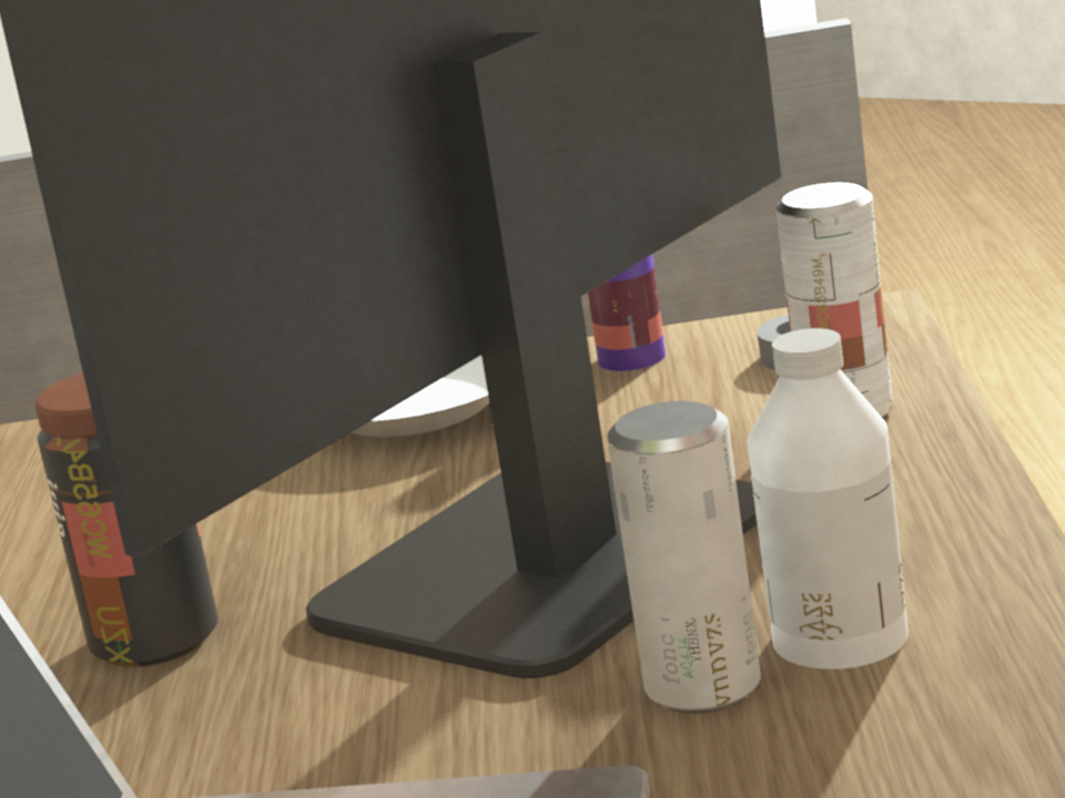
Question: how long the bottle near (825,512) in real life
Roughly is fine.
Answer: 16 cm

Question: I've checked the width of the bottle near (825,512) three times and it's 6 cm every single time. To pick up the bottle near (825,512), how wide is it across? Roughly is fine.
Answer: 6 cm

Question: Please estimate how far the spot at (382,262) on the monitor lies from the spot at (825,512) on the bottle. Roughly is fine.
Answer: 23 cm

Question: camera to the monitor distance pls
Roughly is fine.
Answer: 103 cm

